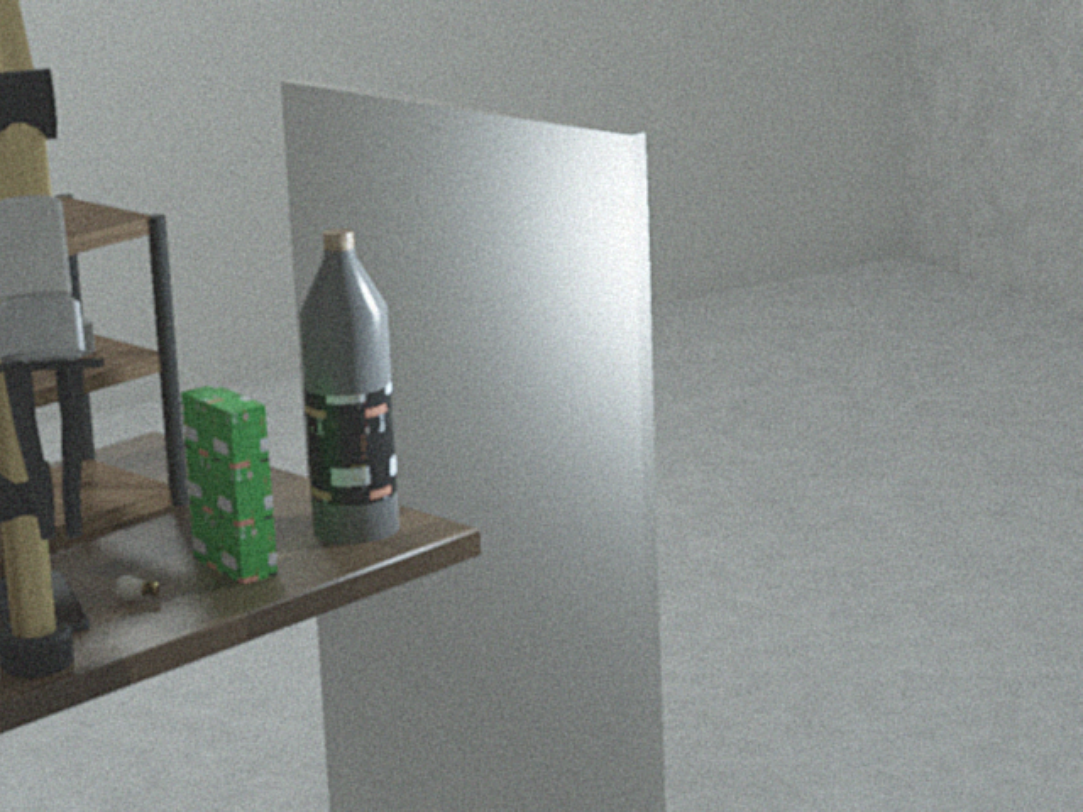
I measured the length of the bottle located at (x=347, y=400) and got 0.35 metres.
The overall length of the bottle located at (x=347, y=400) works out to 0.35 metres.
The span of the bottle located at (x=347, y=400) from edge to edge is 0.09 metres.
